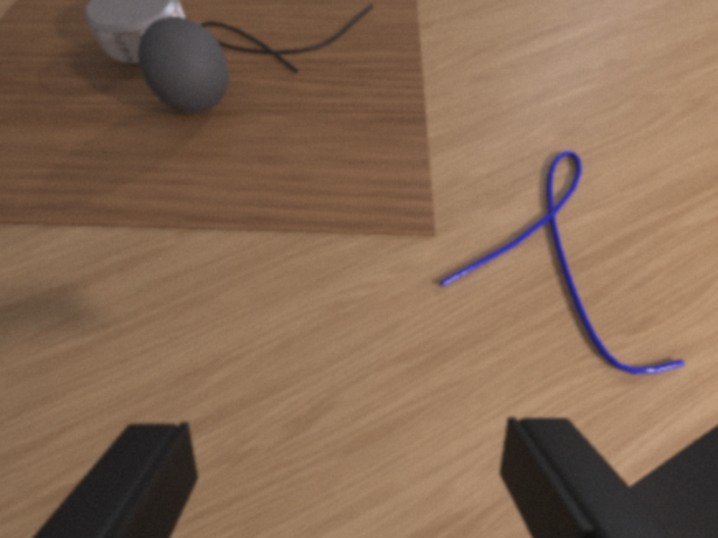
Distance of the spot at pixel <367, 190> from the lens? 27.5 cm
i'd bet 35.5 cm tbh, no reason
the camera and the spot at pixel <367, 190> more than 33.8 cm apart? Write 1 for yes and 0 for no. 0
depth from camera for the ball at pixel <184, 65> 26.3 cm
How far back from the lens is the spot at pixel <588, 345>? 22.1 cm
